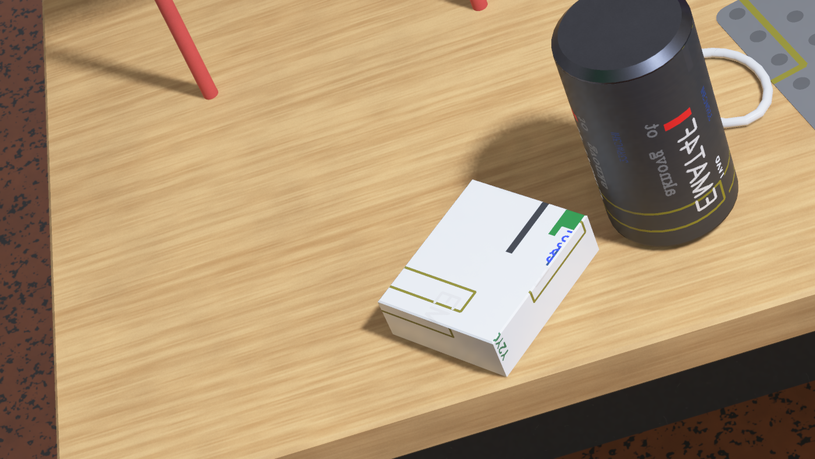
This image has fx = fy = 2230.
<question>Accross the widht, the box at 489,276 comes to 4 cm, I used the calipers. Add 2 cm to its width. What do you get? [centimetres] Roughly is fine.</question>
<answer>6 cm.</answer>
